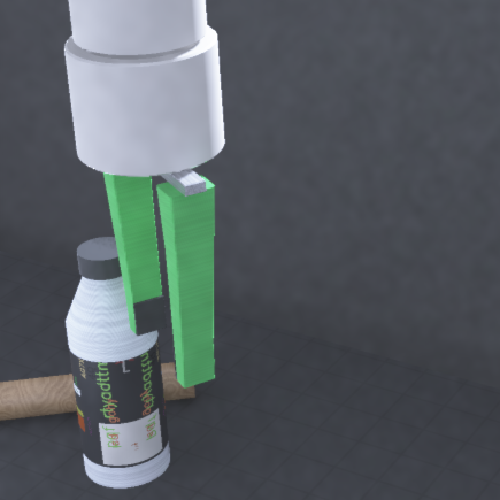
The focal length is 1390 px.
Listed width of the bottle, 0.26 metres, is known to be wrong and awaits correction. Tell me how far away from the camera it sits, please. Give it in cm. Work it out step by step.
True span: about 5.2 cm
Endpoints: (71, 367), (159, 356)
Span in the image = sqrt((159 - 71)^2 + (367 - 356)^2) = 89 px
Distance = focal length * true span / span in the image = 1390 * 5.2 / 89 = 81.2 cm
